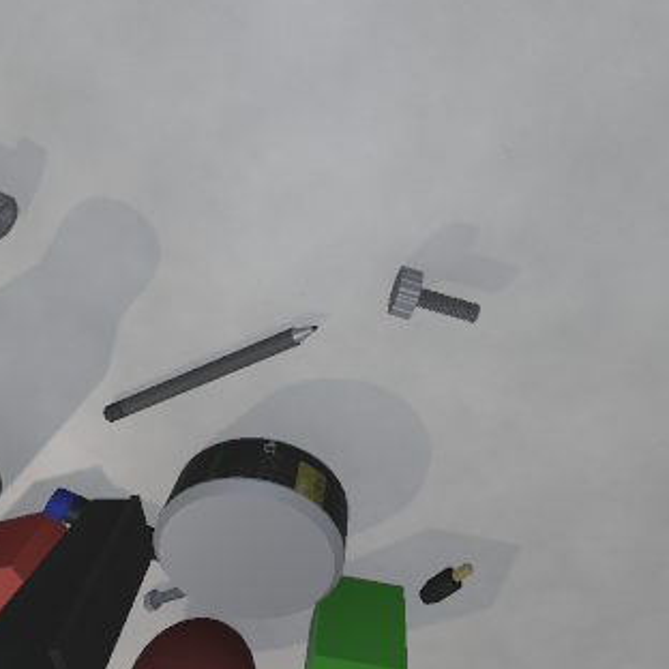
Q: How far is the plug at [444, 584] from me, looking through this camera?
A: About 271 millimeters
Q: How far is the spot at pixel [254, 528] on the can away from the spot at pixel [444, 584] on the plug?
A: About 110 millimeters
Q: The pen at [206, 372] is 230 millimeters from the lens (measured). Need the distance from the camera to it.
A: 230 millimeters
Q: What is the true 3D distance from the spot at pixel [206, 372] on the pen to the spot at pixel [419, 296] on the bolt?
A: About 97 millimeters
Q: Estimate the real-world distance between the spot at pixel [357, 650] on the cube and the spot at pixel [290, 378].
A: About 136 millimeters
